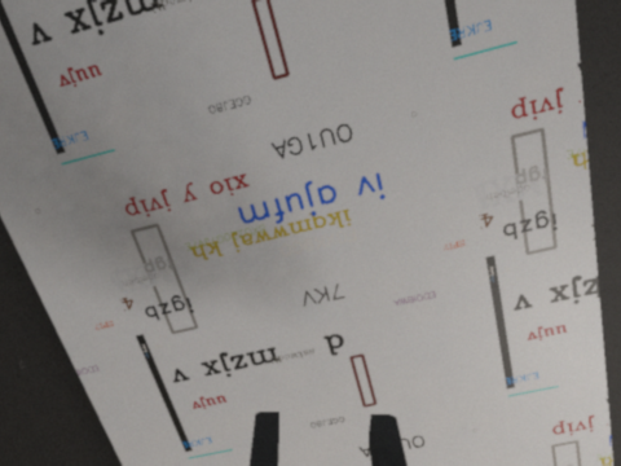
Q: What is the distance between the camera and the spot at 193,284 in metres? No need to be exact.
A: 0.18 meters.
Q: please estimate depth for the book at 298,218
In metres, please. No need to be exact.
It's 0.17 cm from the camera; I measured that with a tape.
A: 0.17 cm can't be right. It looks like about 0.17 meters.
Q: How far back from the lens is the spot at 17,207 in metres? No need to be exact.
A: 0.17 meters.
